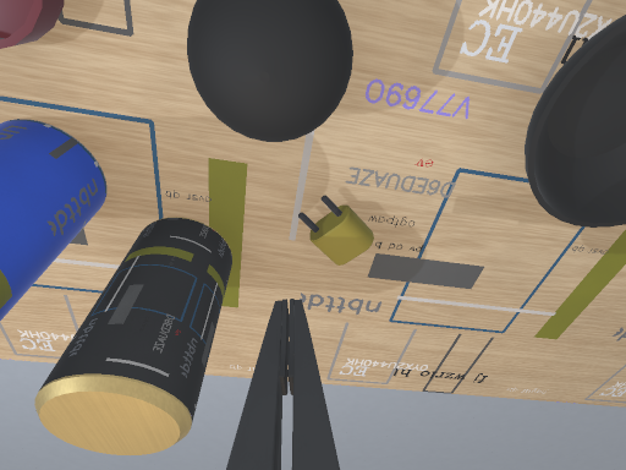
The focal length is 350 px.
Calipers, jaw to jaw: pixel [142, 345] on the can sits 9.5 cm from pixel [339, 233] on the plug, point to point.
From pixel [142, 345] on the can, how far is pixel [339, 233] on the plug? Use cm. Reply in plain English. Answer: It's 9.5 cm, as stated.
